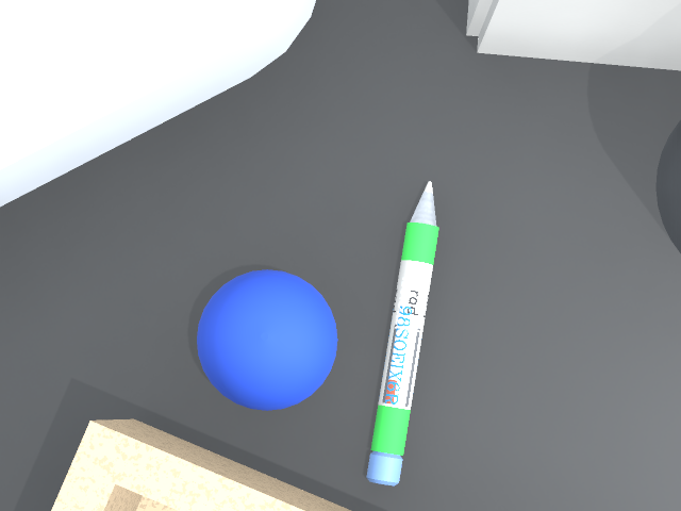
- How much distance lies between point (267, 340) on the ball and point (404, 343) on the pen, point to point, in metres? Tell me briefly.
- roughly 0.047m
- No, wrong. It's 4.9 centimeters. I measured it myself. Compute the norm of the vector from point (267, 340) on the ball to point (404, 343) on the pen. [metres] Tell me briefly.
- Based on your figure, 0.049m.
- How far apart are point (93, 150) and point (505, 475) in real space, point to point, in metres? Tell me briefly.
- 0.154m
